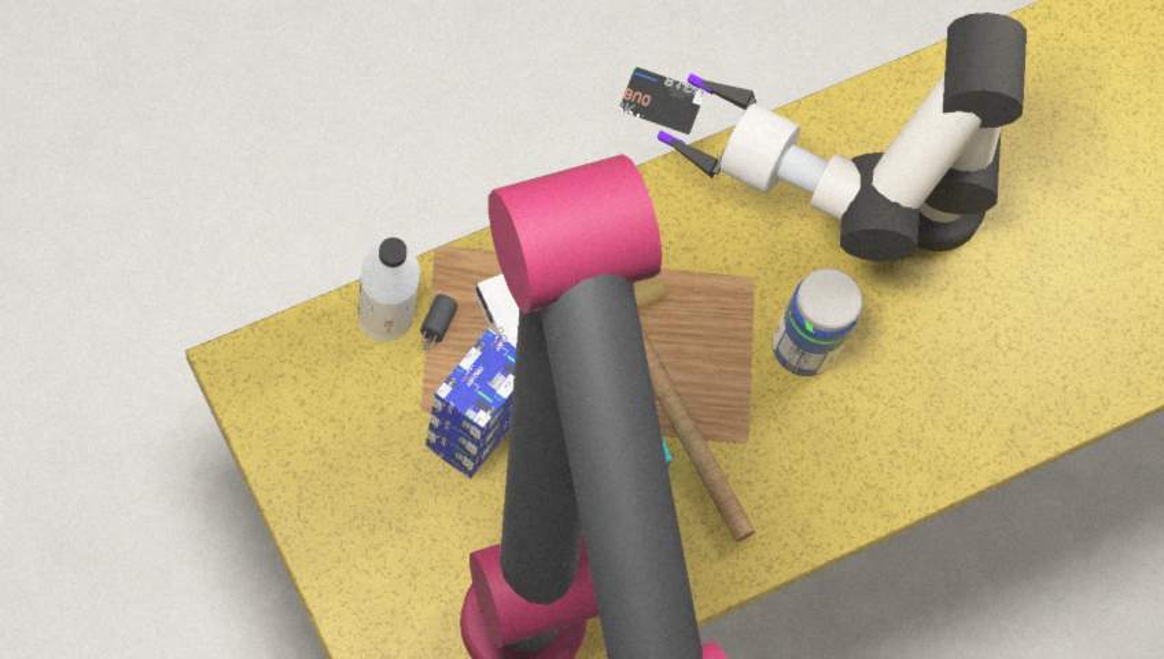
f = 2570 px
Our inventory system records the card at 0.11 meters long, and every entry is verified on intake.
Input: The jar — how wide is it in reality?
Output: approx. 0.1 meters
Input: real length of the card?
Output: 0.11 meters
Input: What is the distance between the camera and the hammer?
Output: approx. 3.76 meters
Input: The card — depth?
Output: approx. 3.76 meters
